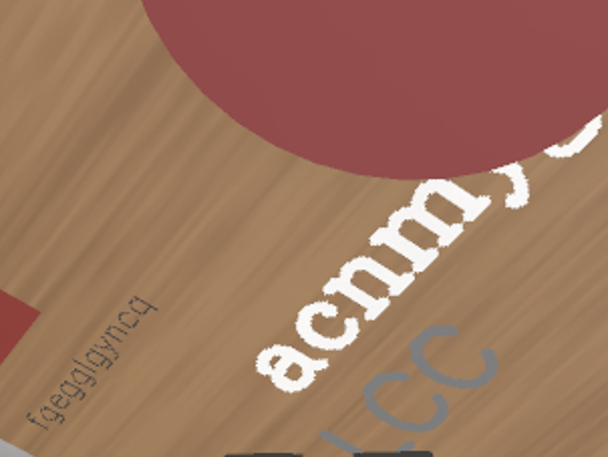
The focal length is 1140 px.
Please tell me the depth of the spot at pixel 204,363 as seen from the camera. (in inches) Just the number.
10.7

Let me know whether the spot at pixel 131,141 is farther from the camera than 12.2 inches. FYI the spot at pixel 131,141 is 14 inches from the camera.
yes

